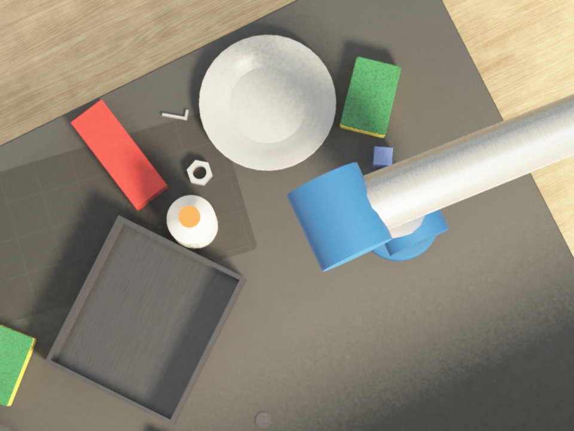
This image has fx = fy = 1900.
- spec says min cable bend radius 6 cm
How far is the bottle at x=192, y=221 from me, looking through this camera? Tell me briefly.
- Roughly 259 cm from the viewpoint.
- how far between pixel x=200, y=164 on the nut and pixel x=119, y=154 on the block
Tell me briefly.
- approx 12 cm
